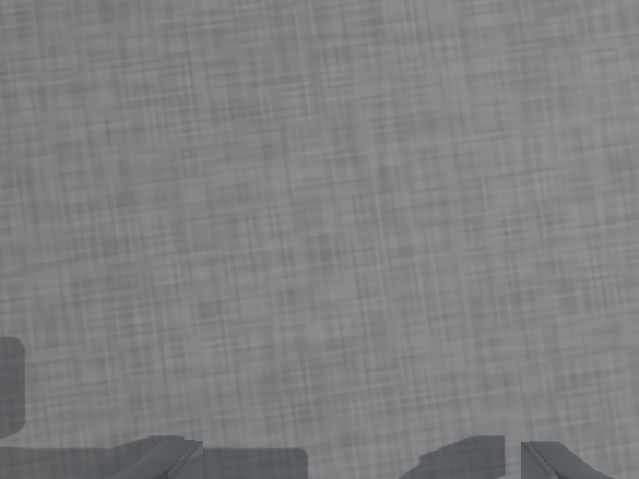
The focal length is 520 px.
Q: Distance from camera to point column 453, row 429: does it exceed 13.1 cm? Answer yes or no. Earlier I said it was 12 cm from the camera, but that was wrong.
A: yes
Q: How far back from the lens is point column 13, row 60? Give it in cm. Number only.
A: 16.9
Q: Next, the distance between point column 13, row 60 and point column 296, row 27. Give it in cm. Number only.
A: 8.9
